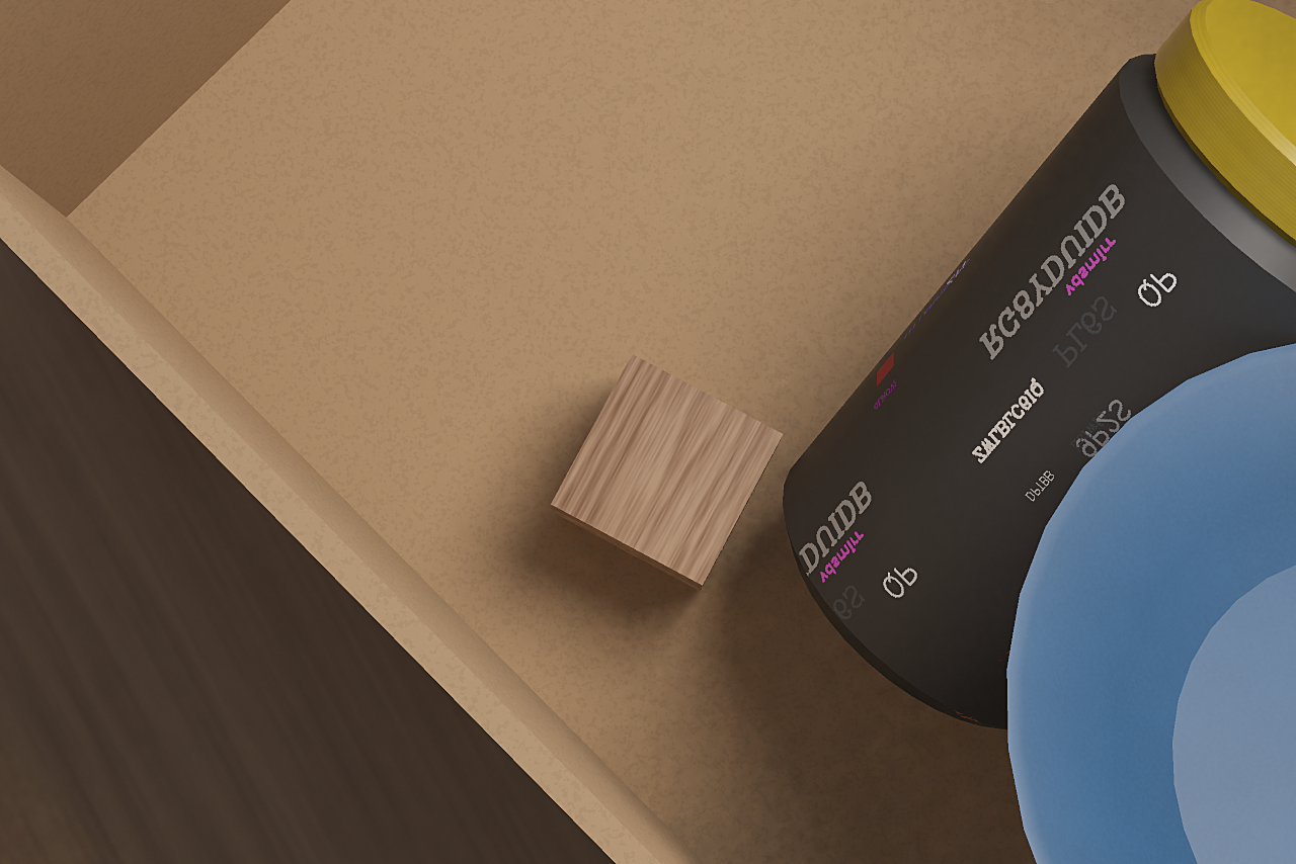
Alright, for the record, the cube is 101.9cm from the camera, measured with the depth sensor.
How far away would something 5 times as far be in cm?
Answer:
It works out to 509.5cm.
